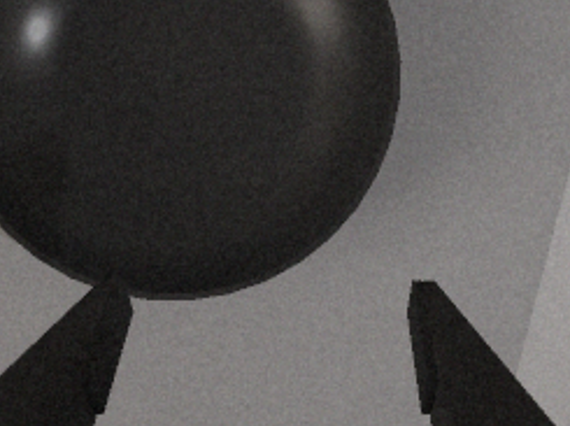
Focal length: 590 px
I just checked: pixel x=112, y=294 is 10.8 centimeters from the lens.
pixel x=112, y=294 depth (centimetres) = 10.8
